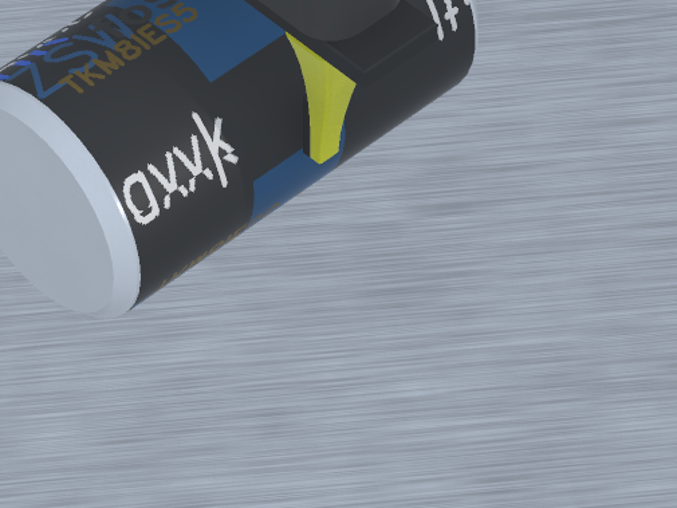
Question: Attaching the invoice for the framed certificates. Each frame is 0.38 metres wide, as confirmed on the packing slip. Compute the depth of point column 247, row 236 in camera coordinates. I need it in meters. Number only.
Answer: 2.185

